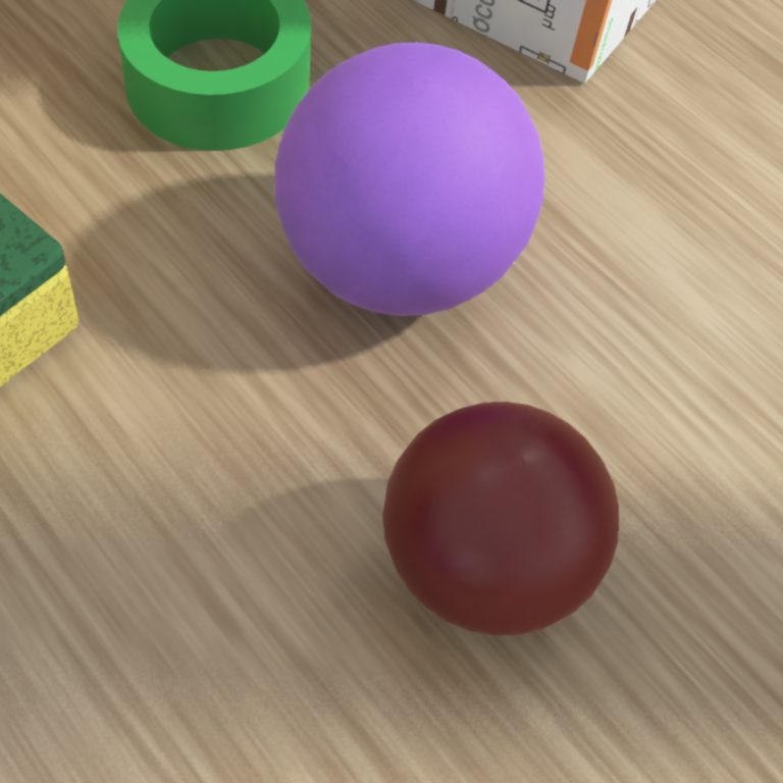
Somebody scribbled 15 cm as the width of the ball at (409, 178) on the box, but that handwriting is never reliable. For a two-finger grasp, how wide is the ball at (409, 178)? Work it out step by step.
Depth ≈ 25.3 cm
Endpoints: (274, 179), (543, 179)
Size in the image = 543 - 274 = 269 px
Focal length ≈ 1240 px
True size = depth × size in the image / focal length = 25.3 × 269 / 1240 = 5.5 cm
